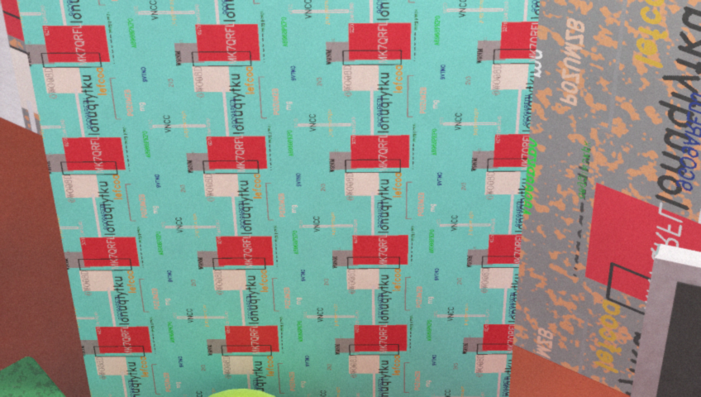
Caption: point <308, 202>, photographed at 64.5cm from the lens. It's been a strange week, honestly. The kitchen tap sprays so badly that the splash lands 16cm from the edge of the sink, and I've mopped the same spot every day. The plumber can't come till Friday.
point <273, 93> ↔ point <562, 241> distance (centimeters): 35.5
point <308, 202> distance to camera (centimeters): 64.5
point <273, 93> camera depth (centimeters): 60.8
